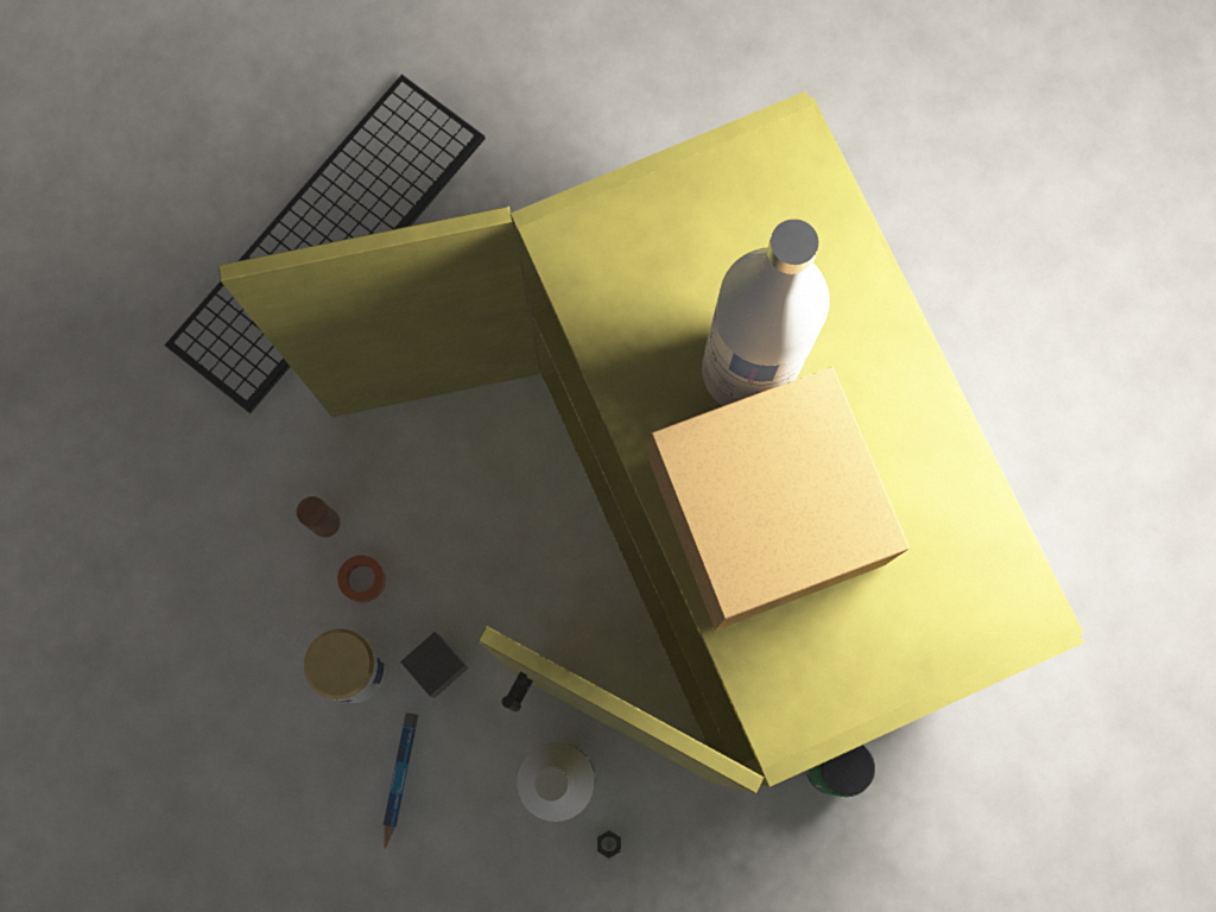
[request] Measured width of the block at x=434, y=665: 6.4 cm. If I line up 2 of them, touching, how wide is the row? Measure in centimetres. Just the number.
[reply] 12.8
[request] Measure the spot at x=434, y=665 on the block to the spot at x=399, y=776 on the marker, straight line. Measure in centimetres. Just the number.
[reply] 16.6
